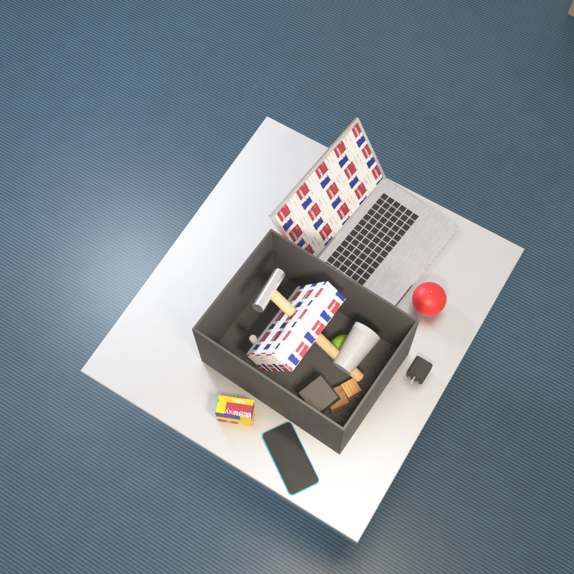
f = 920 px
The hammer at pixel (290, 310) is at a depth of 6.7ft.
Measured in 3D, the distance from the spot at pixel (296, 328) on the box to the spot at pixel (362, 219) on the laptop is 1.5ft.
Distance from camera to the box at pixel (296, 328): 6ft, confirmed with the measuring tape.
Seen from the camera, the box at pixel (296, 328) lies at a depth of 6ft.
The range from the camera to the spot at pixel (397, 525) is 8.4ft.
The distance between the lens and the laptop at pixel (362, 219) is 7.1ft.
